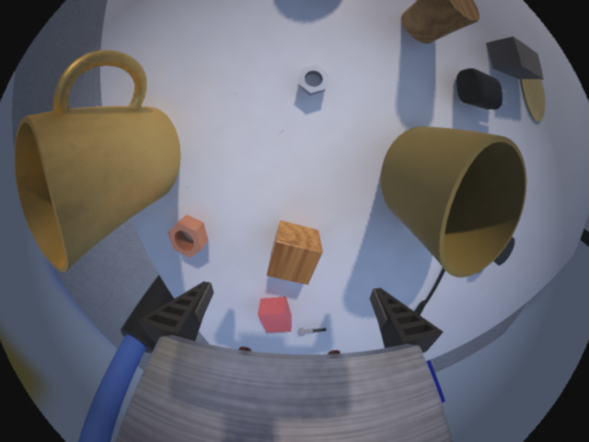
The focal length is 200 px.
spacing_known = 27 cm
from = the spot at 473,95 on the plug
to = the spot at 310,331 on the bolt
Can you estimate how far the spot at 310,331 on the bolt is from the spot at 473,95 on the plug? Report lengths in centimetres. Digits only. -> 27
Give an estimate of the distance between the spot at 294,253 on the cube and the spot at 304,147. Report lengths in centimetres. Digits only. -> 7
